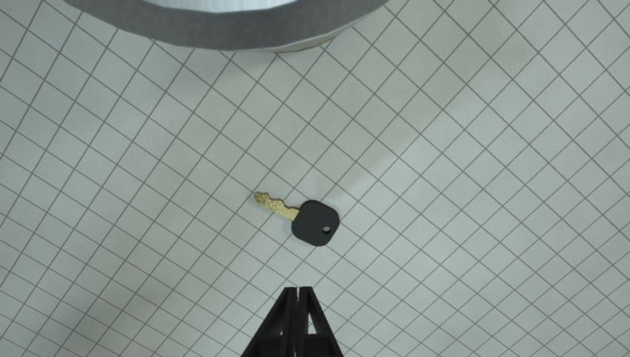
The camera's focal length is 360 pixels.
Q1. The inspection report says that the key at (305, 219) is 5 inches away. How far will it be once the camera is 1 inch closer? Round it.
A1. 4 inches

